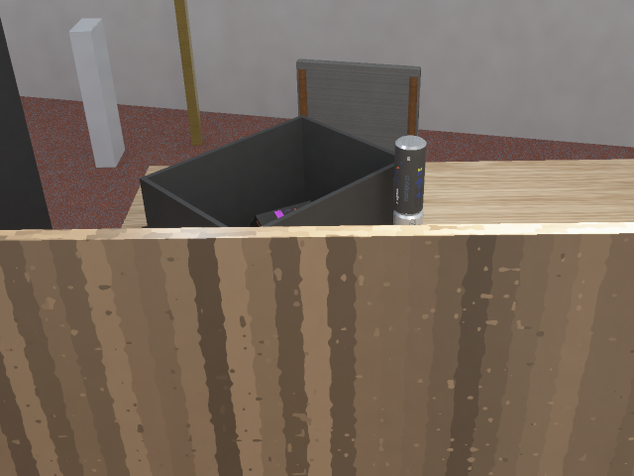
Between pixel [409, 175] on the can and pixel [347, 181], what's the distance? 29 cm
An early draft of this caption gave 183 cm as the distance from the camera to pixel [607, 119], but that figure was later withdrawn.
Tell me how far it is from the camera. 383 cm
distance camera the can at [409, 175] 130 cm
